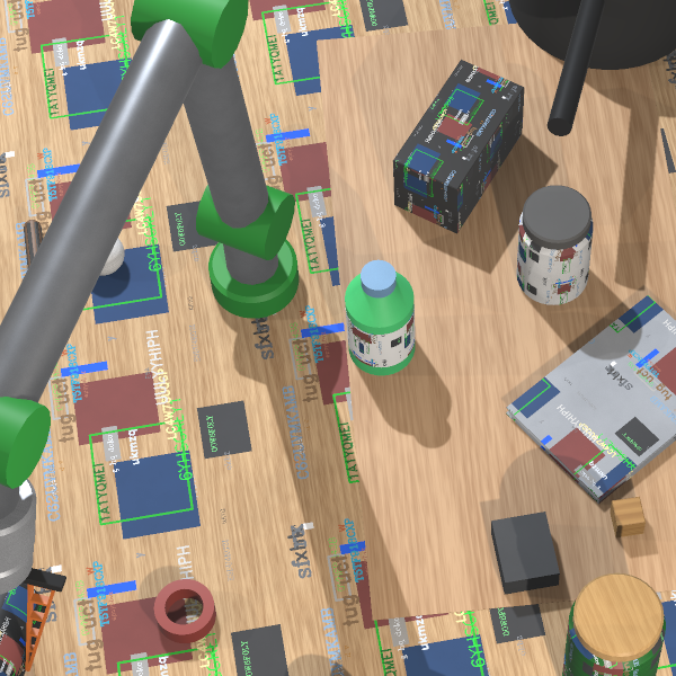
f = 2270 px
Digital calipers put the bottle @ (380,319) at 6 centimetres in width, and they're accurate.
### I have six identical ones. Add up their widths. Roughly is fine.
That comes to 36 centimetres.

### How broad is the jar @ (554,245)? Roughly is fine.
7 centimetres wide.

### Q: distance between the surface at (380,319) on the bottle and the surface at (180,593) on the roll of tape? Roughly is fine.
29 centimetres

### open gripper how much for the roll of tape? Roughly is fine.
5 centimetres wide.

